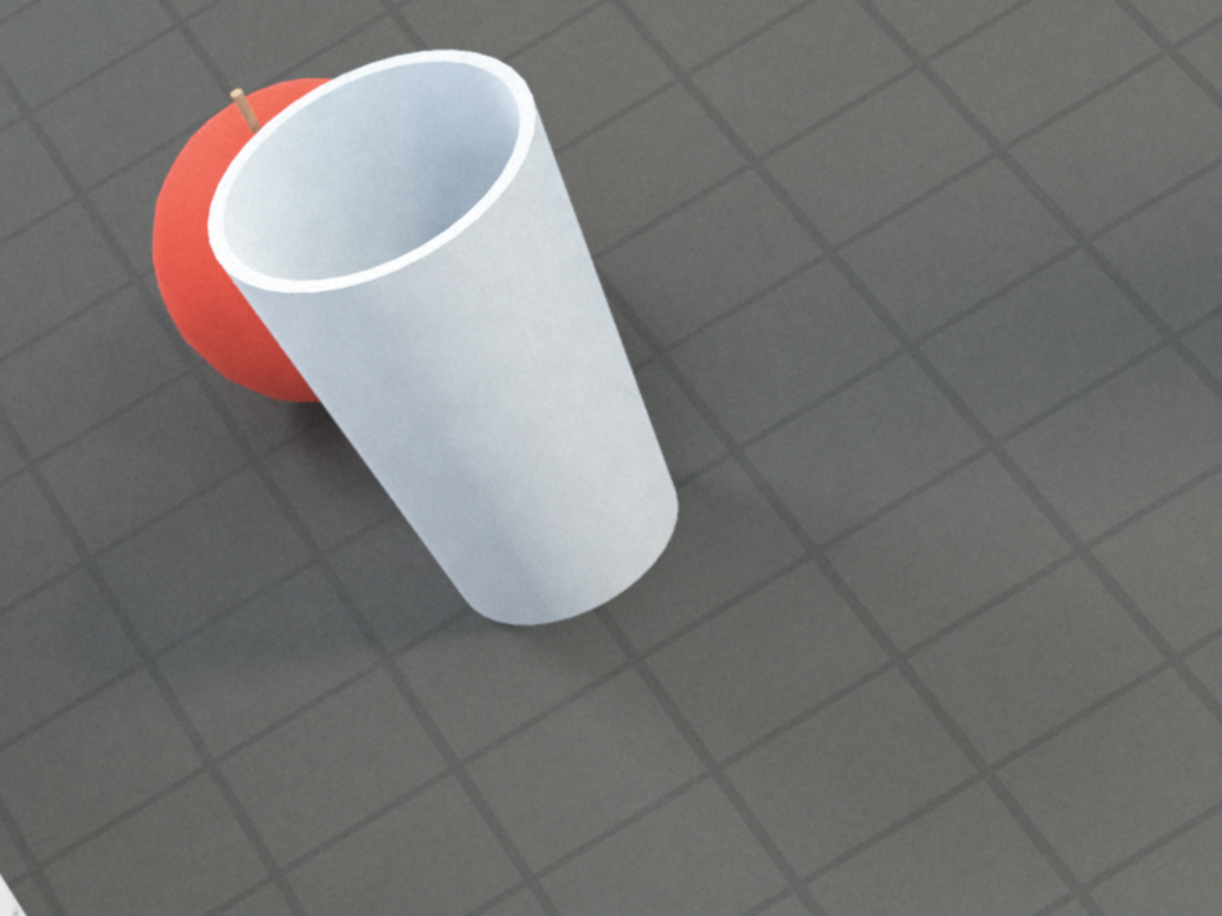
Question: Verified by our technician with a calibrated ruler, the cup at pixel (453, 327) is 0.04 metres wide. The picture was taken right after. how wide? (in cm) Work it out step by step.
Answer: Physical size = 4.0 cm (your figure)
Answer: 4.0 cm
